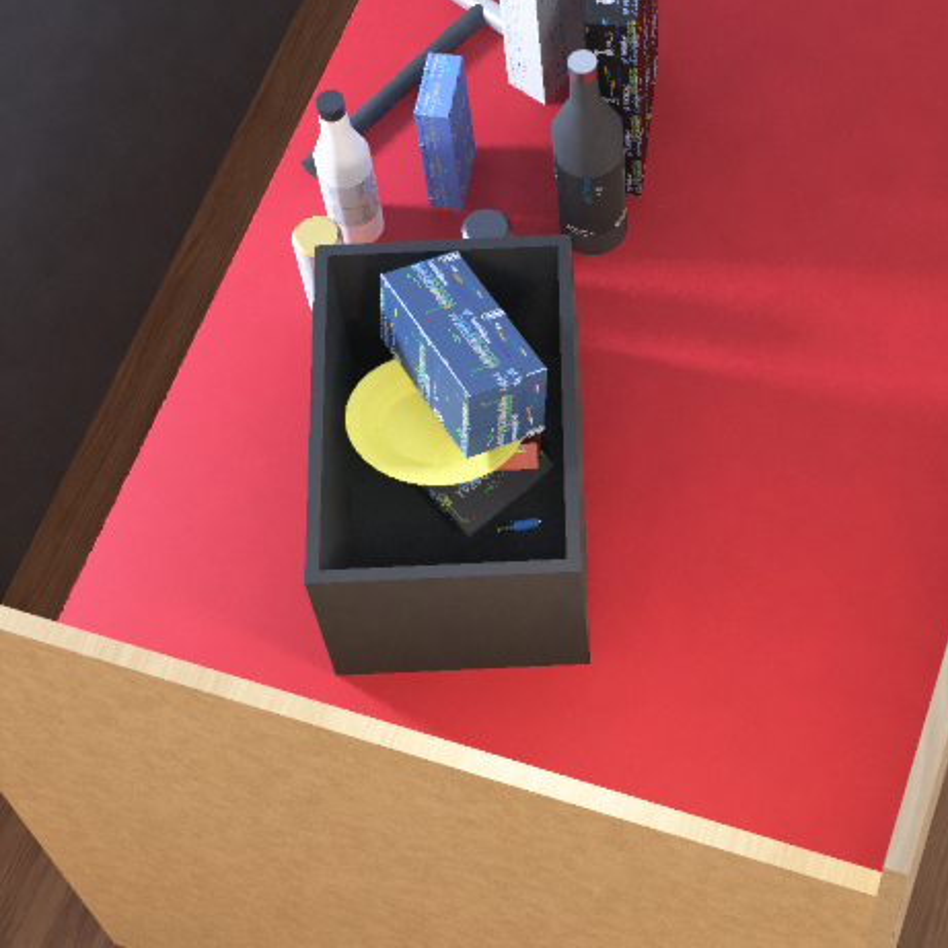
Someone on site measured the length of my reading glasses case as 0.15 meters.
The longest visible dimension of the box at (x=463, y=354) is 0.2 meters.
